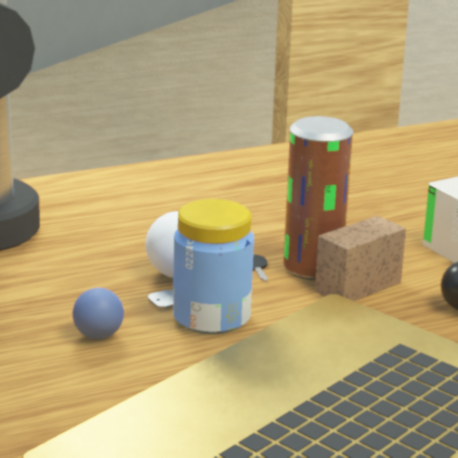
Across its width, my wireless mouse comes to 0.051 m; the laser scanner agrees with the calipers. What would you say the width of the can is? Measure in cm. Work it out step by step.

Distance from the camera ≈ 105.0 cm
Edges: (287, 196), (347, 200)
Apparent size = √((347 - 287)² + (200 - 196)²) = 60 px
Focal length ≈ 1240 px
True size = distance from the camera · apparent size / focal length = 105.0 · 60 / 1240 = 5.1 cm
